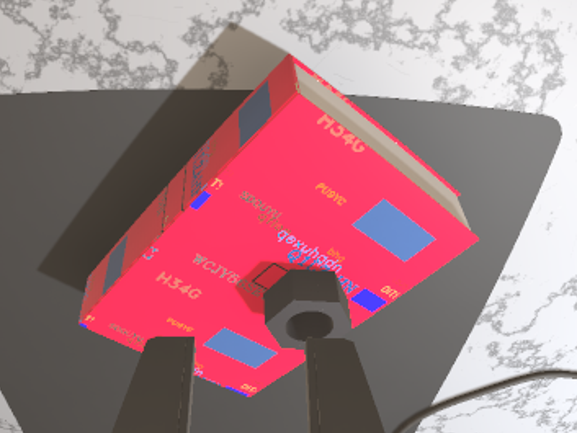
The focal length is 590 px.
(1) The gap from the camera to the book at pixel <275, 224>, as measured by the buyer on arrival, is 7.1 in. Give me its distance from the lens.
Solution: 7.1 in
